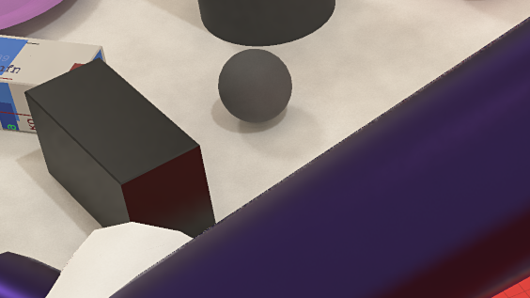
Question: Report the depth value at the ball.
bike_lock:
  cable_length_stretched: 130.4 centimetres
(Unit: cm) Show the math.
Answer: True span ~ 4.2 cm
Opposite edges: (218, 86), (291, 86)
Span in the image = 291 - 218 = 73 px
Focal length ~ 1400 px
Distance = focal length * true span / span in the image = 1400 * 4.2 / 73 = 80.5 cm
